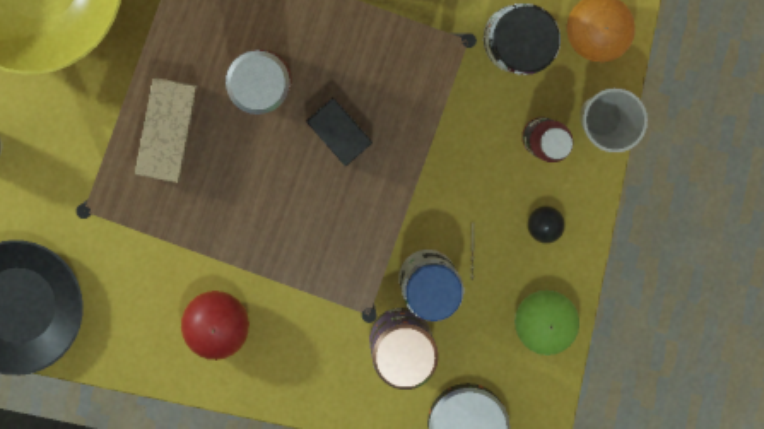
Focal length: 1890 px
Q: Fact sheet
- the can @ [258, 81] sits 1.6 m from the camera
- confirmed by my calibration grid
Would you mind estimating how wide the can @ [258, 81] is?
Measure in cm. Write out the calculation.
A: Distance = 160.0 cm, as given
Edges: (235, 104), (281, 58)
Size in the image = √((281 - 235)² + (104 - 58)²) = 65 px
Actual size = distance · size in the image / focal length = 160.0 · 65 / 1890 = 5.5 cm
